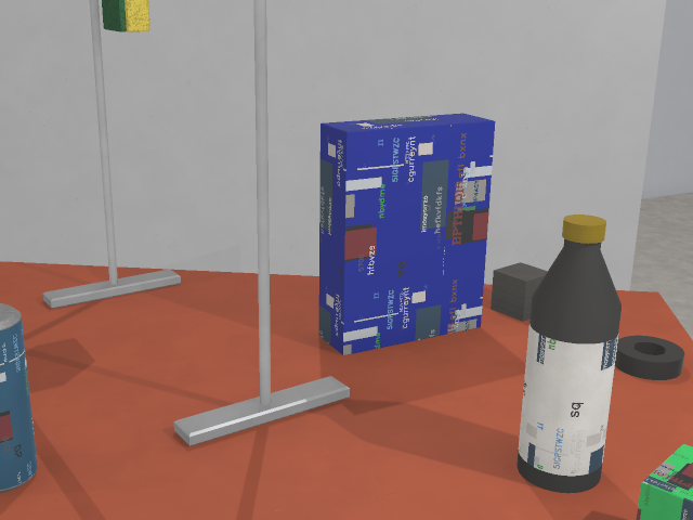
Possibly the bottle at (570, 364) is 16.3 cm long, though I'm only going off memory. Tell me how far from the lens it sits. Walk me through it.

Physical size ≈ 21.0 cm
Opposite edges: (555, 491), (586, 215)
Apparent size = √((586 - 555)² + (491 - 215)²) = 278 px
Focal length ≈ 870 px
Distance from the camera = focal length × physical size / apparent size = 870 × 21.0 / 278 = 65.7 cm
